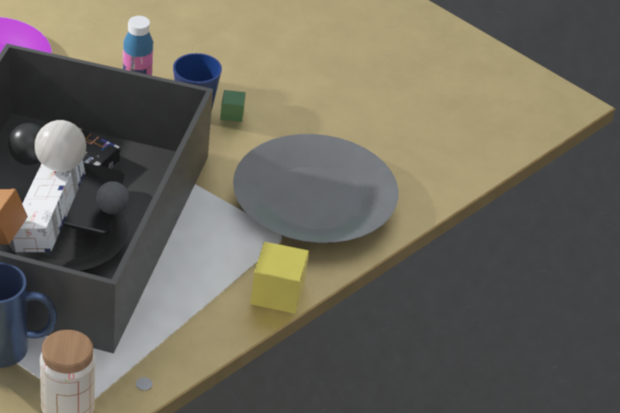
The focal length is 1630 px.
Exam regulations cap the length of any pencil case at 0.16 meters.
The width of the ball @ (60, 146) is 0.06 meters.
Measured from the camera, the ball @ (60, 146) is 2.09 meters away.
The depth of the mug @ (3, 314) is 1.93 meters.
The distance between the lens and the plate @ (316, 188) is 2.23 meters.
